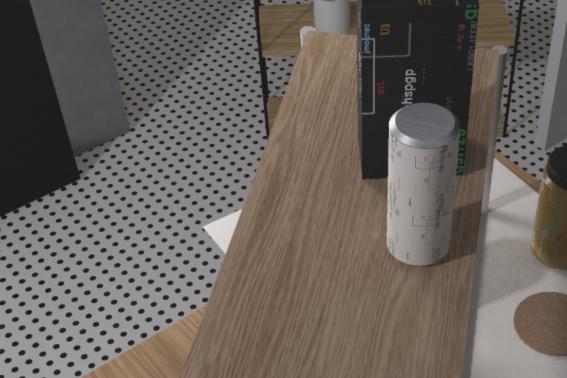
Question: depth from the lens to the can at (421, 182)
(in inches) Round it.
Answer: 29 in

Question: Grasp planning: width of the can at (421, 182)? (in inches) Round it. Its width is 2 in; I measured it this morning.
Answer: 2 in

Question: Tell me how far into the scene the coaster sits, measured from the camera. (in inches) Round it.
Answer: 42 in

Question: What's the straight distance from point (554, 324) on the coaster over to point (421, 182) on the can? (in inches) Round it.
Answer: 15 in

